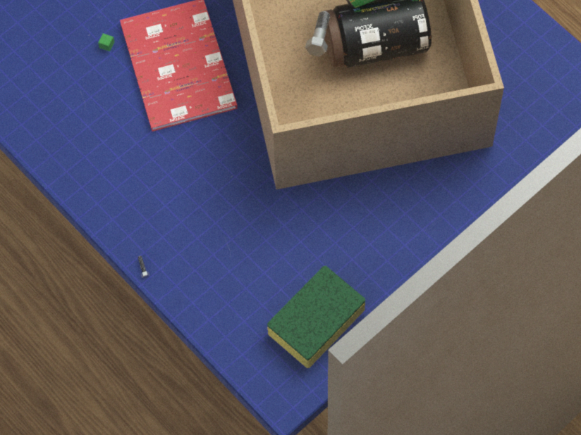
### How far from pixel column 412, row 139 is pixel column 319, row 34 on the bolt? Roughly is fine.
0.2 metres

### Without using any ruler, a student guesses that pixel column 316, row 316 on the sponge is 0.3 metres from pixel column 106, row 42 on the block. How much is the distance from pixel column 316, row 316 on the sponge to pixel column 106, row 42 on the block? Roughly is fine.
0.5 metres

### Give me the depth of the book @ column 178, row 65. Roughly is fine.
2.5 metres

